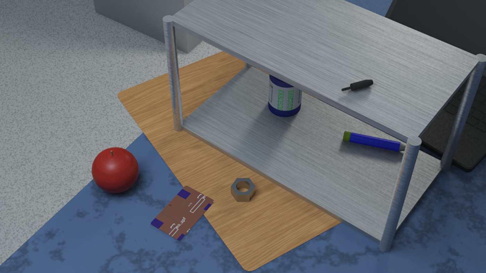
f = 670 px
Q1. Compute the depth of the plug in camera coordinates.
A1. 82.9 cm

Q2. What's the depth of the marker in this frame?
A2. 104.5 cm

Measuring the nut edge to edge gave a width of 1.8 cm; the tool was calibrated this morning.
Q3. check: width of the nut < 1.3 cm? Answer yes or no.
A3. No

